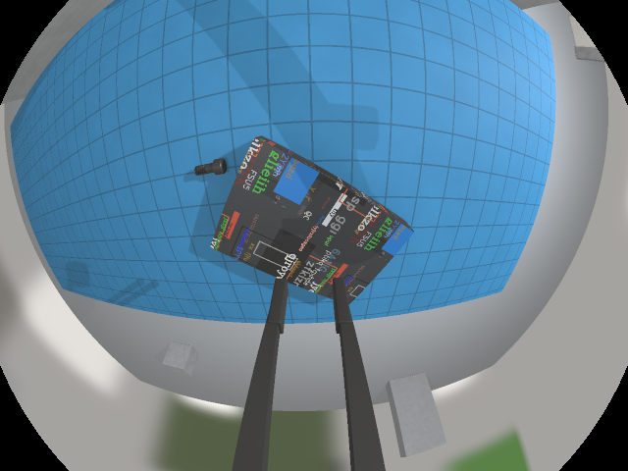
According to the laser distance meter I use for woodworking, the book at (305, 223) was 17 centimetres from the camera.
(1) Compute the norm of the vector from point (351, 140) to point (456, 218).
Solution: around 15 centimetres
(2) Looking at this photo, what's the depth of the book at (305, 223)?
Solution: 17 centimetres
